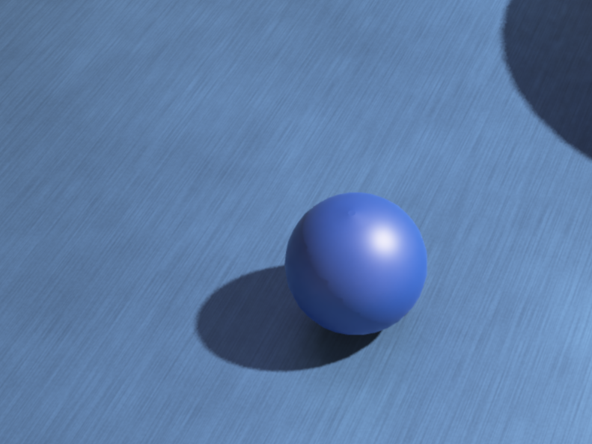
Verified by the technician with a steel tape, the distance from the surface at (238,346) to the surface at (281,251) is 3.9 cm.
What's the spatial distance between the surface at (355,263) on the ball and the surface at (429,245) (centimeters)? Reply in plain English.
I get 5.7 cm.

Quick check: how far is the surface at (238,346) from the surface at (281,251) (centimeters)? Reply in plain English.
I get 3.9 cm.

